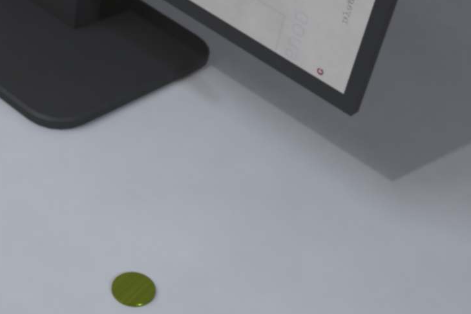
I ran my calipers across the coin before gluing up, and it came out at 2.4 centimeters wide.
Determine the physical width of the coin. 2.4 centimeters
